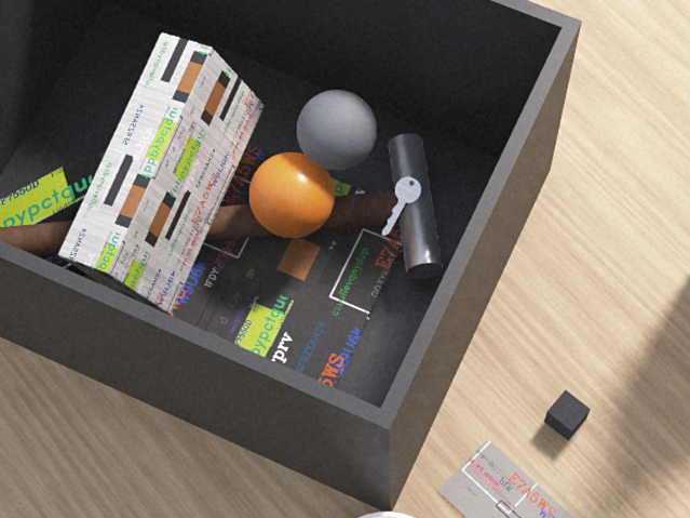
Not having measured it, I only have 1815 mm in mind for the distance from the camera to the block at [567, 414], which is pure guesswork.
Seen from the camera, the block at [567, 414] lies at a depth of 1083 mm.
